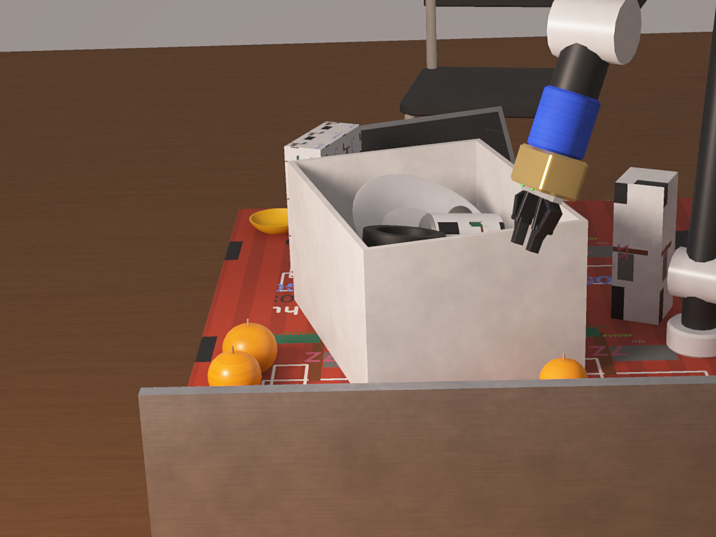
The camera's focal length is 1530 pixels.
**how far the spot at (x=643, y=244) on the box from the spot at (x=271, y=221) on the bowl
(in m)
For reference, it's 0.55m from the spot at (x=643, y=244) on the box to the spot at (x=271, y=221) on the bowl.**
0.55m

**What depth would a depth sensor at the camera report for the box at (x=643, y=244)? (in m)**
around 1.61m

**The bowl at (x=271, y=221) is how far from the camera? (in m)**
around 1.97m

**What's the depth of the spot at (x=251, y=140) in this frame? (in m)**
around 3.96m

